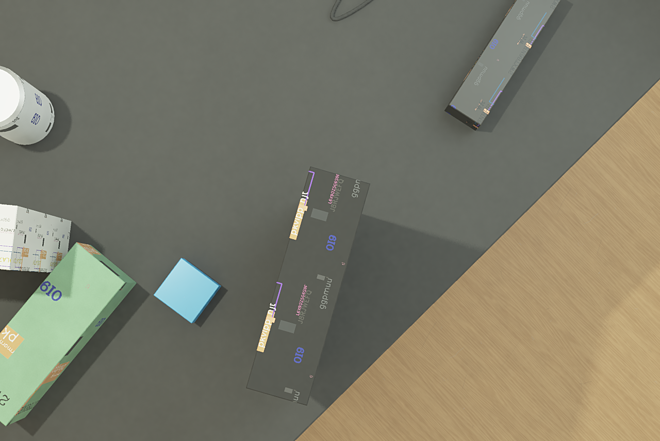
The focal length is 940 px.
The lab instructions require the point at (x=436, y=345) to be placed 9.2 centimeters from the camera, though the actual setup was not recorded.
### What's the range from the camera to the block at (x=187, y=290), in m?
1.057 m

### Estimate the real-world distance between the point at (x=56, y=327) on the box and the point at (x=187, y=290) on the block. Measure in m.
0.146 m

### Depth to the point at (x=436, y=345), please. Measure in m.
1.732 m

